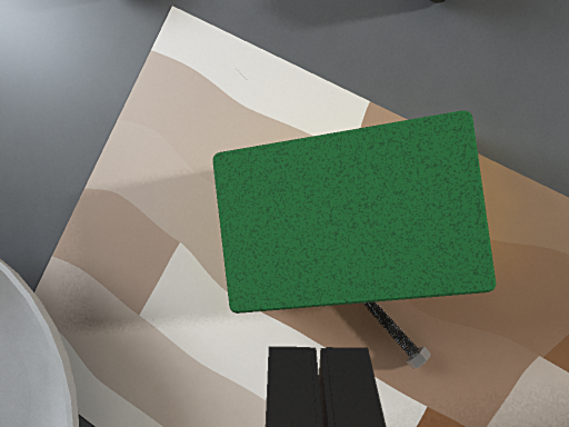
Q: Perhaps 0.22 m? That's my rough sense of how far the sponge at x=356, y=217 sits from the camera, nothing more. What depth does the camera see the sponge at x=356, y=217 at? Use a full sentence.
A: The z-distance from the camera to the sponge at x=356, y=217 is 0.191 m.
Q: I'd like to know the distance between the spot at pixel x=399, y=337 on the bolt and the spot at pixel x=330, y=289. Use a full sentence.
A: The 3D distance between the spot at pixel x=399, y=337 on the bolt and the spot at pixel x=330, y=289 comes to 0.049 m.
